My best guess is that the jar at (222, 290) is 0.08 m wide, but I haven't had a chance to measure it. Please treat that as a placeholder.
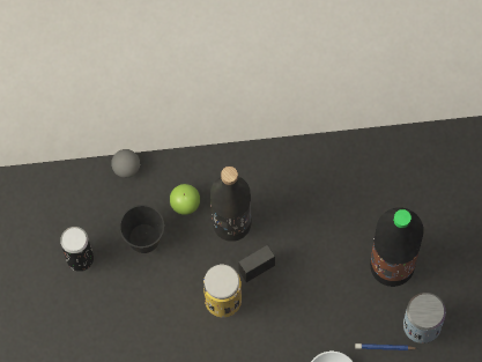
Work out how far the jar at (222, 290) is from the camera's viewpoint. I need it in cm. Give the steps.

Actual span ≈ 7.0 cm
Endpoints: (204, 290), (241, 290)
Apparent span = 241 - 204 = 37 px
Focal length ≈ 2070 px
Depth = focal length × actual span / apparent span = 2070 × 7.0 / 37 = 391.6 cm
